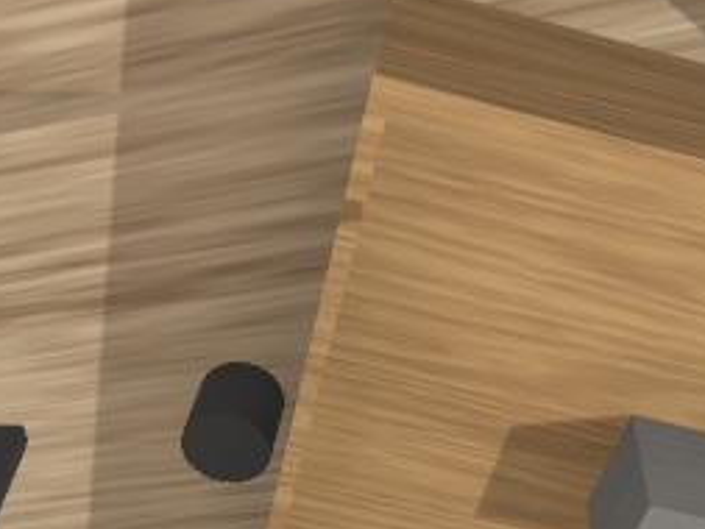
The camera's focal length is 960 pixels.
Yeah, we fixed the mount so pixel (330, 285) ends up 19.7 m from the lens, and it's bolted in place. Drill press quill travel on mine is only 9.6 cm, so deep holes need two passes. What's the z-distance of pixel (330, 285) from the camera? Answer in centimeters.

I think there's been a mix-up: it looks like 19.7 cm, not 19.7 m.

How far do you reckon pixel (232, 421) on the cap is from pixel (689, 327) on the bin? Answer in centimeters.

12.8 cm

